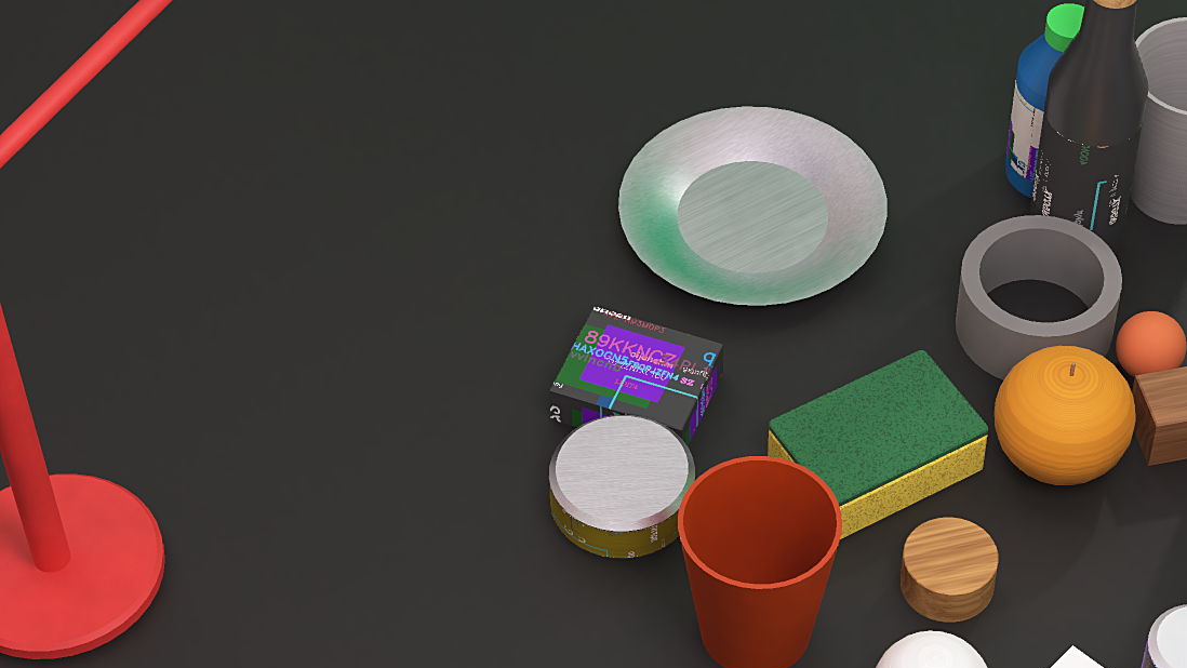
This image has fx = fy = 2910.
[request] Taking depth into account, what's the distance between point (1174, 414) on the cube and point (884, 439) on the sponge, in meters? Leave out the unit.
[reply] 0.17
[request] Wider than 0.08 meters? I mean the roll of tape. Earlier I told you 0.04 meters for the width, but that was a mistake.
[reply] Yes.
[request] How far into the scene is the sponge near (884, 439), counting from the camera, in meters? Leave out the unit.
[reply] 1.7
